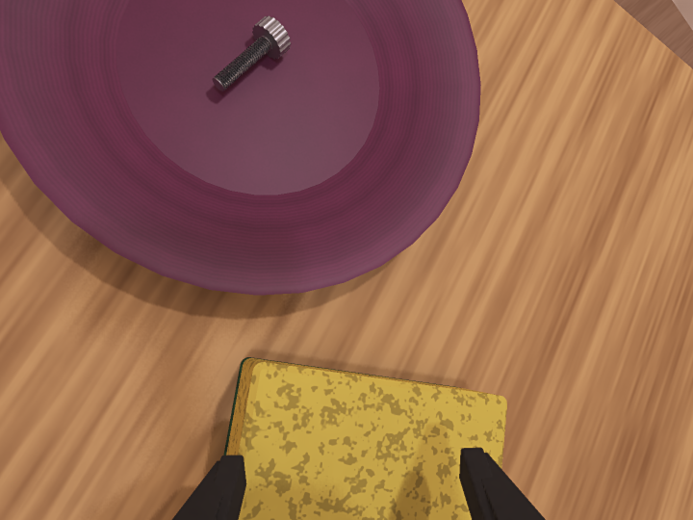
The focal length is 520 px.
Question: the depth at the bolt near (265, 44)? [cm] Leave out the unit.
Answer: 19.3

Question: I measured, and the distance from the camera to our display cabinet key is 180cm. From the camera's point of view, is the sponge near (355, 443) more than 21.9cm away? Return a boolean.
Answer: False

